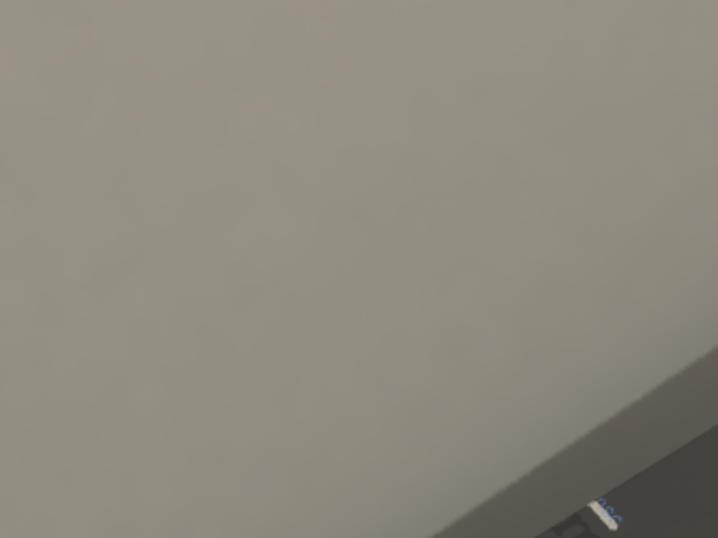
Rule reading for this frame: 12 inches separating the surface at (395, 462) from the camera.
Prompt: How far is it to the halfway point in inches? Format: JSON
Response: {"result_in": 6}

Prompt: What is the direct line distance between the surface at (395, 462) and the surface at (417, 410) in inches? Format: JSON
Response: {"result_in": 0.3}

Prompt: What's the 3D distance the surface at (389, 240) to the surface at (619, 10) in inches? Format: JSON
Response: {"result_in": 1.4}

